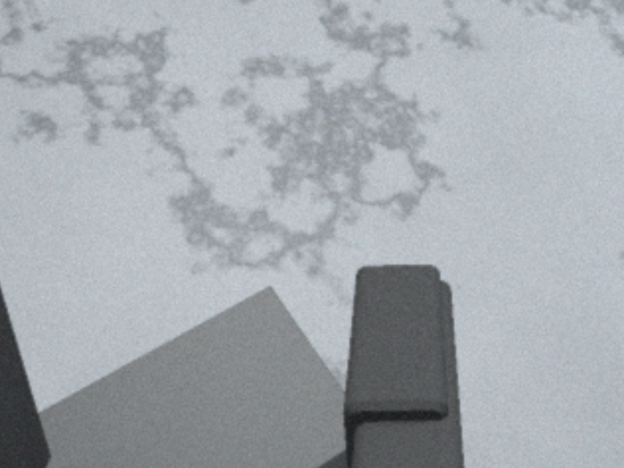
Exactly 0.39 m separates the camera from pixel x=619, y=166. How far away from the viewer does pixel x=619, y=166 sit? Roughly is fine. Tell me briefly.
The camera sees pixel x=619, y=166 at a depth of 0.39 m.
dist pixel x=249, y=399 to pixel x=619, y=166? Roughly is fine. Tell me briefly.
Straight-line distance, pixel x=249, y=399 to pixel x=619, y=166: 0.2 m.
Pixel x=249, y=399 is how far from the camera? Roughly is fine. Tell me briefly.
Measured from the camera, pixel x=249, y=399 is 0.28 m away.
